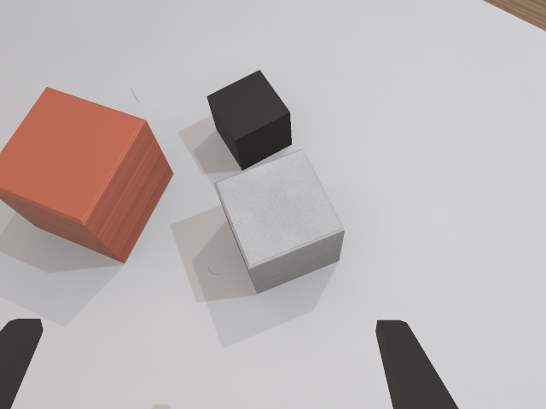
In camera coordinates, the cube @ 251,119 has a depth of 23.8 cm.
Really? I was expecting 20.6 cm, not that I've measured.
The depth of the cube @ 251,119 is 23.8 cm.
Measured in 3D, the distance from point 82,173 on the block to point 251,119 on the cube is 7.9 cm.
